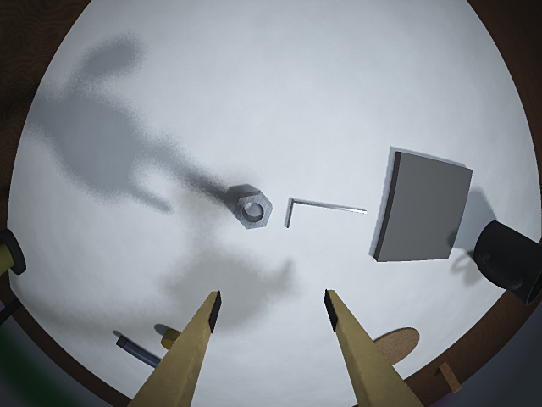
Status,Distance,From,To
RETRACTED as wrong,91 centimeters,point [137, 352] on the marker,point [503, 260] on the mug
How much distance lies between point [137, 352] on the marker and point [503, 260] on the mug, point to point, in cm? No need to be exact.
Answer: approximately 49 centimeters
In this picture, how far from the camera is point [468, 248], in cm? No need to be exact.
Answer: approximately 19 centimeters
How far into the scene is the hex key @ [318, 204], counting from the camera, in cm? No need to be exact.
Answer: approximately 17 centimeters
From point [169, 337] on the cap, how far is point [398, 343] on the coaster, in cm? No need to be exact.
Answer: approximately 30 centimeters
